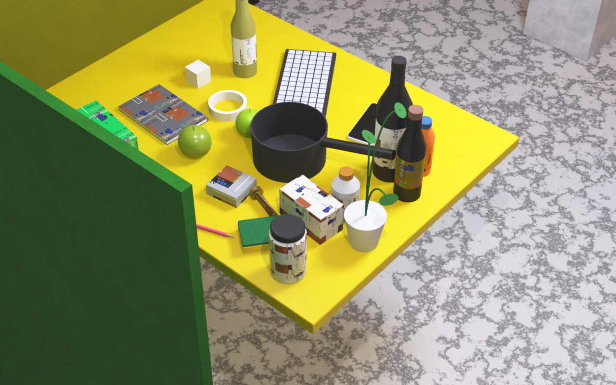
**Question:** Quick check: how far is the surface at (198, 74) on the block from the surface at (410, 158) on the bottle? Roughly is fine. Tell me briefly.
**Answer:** About 0.6 meters apart.

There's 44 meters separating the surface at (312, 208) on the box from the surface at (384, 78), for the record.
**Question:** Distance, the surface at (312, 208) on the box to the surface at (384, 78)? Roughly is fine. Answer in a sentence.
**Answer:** It looks closer to 0.6 meters, so I'd double-check that 44 meters.

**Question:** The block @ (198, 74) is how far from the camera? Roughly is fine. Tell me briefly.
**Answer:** Somewhere near 2.3 meters.

